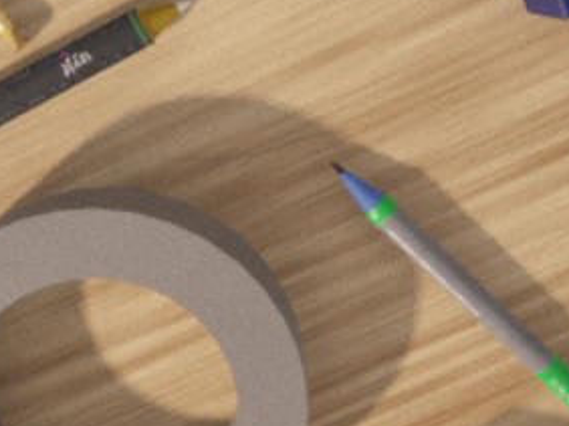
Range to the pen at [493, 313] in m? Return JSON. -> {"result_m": 0.267}
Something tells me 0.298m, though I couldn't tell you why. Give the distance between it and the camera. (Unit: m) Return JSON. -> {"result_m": 0.267}
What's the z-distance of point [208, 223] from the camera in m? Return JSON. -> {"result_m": 0.26}
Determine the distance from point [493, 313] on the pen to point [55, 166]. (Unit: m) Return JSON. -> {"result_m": 0.132}
